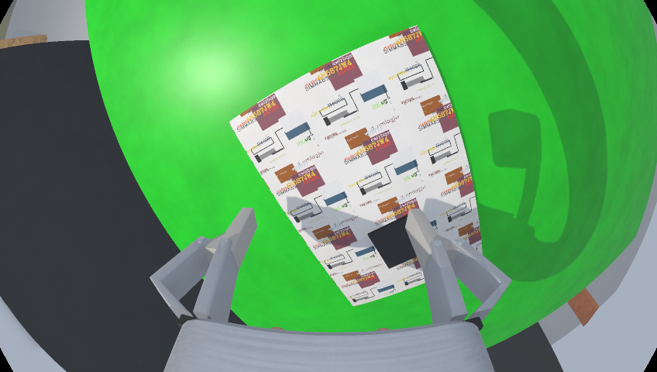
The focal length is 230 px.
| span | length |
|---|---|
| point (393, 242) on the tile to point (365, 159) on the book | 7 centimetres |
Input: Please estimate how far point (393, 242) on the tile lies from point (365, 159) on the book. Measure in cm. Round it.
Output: 7
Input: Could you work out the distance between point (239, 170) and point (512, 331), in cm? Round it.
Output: 51
